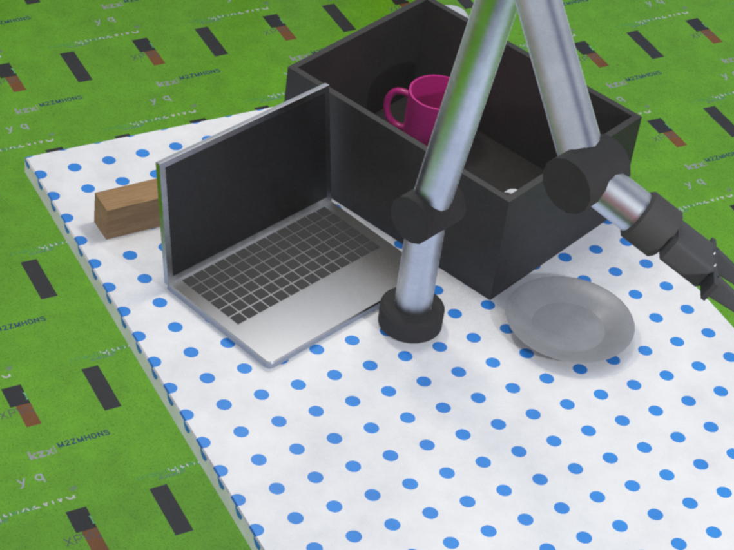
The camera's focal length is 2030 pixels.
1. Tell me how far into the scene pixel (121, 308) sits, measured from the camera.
roughly 8.8 feet
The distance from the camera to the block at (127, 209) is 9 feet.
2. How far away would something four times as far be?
36 feet
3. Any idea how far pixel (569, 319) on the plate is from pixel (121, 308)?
roughly 2 feet
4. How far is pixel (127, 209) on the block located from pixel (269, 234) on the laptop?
roughly 0.6 feet
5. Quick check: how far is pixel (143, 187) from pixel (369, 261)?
roughly 1.1 feet
